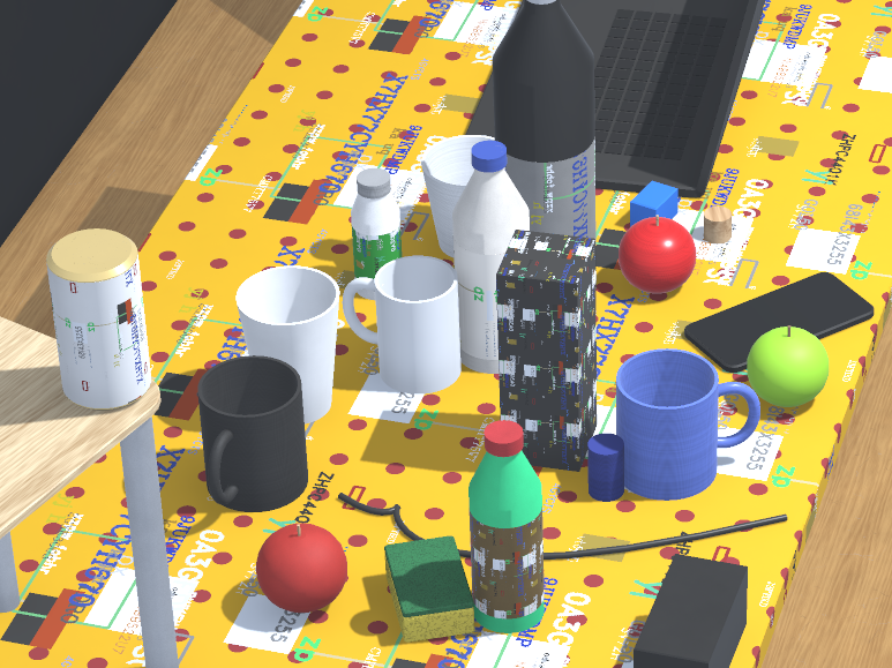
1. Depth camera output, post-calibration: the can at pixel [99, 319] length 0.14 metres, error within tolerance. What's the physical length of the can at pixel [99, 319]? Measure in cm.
14 centimetres.
